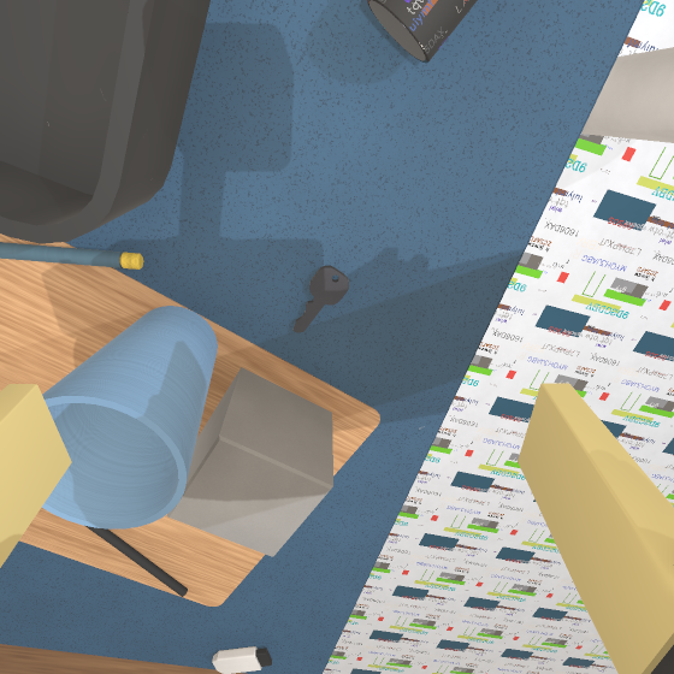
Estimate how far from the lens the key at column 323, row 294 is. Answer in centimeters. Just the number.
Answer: 23.6
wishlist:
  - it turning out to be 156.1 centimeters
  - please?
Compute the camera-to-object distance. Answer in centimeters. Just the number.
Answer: 23.6
